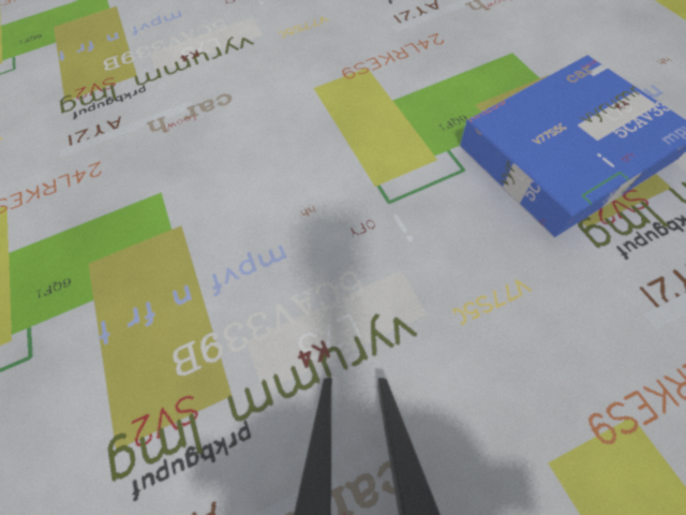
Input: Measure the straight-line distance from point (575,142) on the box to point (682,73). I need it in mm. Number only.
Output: 111
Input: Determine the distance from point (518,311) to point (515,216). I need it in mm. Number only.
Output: 51
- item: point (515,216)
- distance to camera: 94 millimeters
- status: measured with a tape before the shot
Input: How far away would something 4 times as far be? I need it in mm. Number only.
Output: 376
